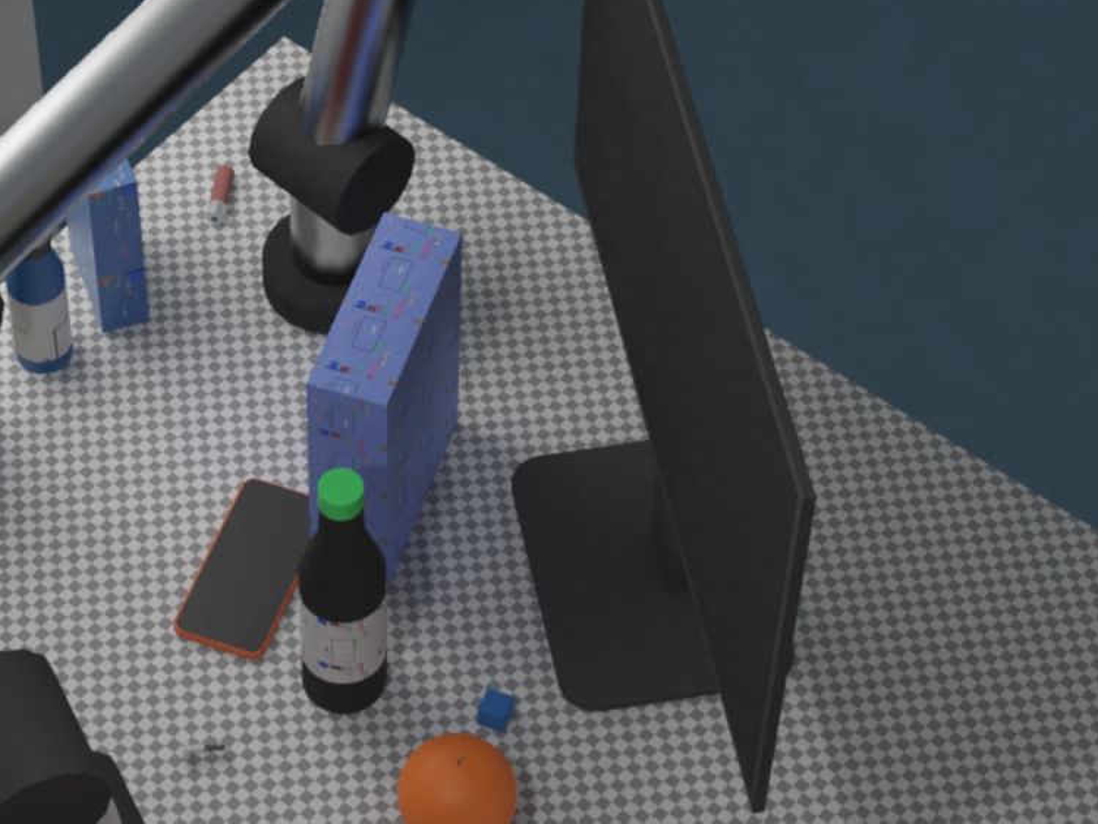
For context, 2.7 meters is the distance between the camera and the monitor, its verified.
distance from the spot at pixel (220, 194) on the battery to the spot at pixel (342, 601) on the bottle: 0.61 meters
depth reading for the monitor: 2.7 meters
